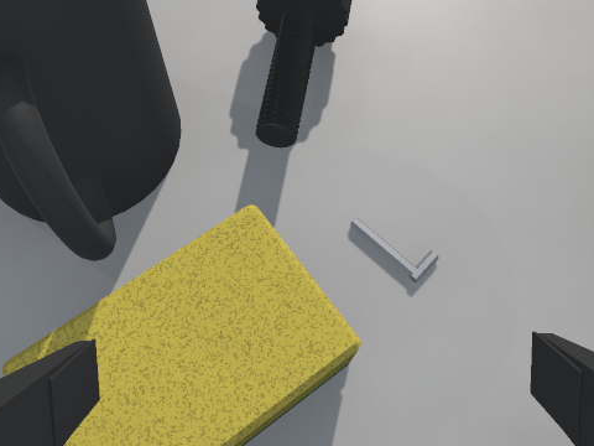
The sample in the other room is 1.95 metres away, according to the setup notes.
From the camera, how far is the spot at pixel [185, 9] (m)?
0.262
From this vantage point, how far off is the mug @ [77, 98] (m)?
0.159
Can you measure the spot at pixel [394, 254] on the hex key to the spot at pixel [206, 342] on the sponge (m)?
0.079
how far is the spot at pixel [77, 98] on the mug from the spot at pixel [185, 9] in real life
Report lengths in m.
0.12
